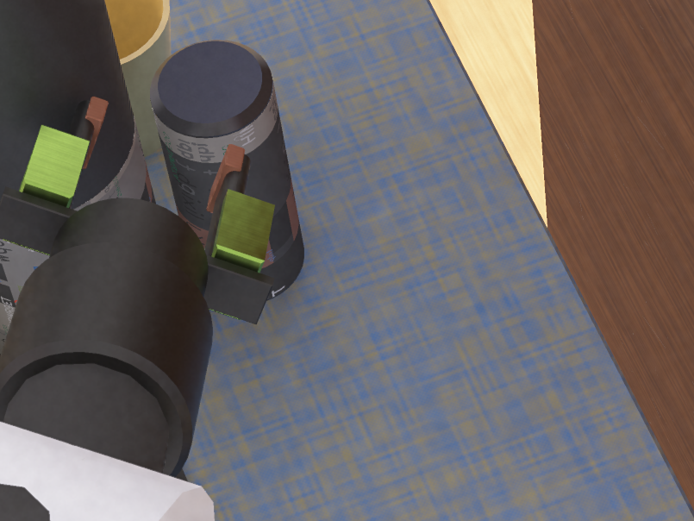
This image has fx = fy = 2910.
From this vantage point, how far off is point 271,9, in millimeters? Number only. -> 1440
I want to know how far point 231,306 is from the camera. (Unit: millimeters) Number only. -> 1086
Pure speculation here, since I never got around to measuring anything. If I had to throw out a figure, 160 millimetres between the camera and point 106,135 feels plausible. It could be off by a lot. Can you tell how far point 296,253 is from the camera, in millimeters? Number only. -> 1329
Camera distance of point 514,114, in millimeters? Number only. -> 2187
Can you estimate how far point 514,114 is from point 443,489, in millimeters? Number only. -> 943
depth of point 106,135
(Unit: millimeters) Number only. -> 1168
